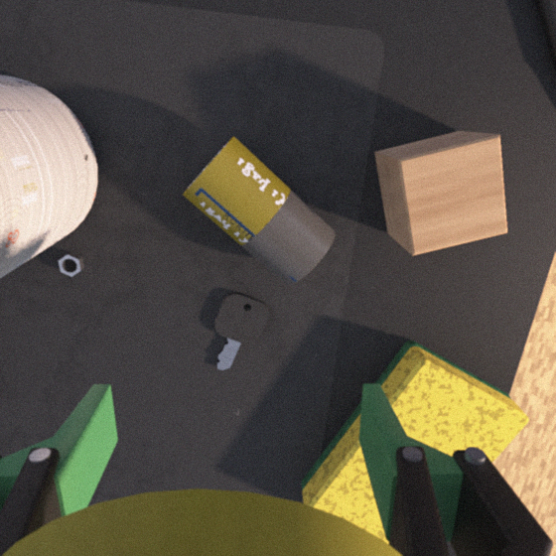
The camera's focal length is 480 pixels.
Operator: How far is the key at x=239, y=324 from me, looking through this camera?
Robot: 24.2 cm or so.
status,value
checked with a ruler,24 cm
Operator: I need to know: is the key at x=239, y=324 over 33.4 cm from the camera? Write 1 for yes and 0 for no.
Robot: 0
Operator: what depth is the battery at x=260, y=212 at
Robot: The camera is 19.3 cm from the battery at x=260, y=212.
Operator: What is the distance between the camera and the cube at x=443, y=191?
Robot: 18.6 cm from the camera.
